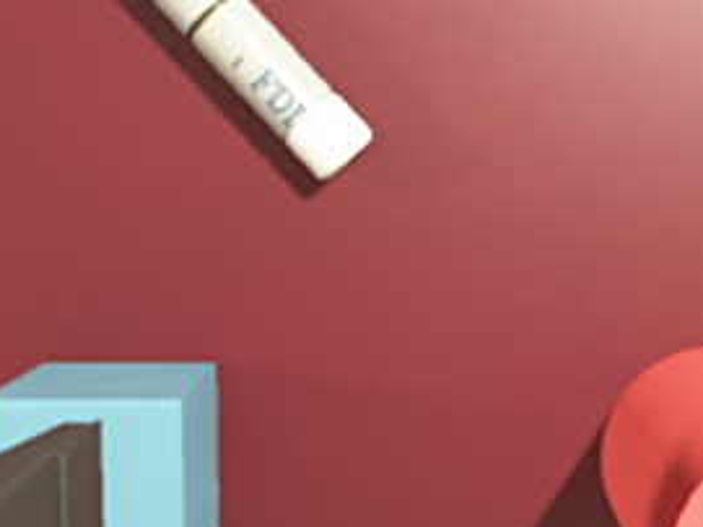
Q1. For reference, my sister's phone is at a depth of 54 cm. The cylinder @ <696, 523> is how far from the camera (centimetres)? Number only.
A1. 17.6

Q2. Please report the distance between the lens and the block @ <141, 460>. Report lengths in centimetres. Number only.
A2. 21.1

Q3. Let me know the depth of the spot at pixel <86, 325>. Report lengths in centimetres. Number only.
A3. 24.7

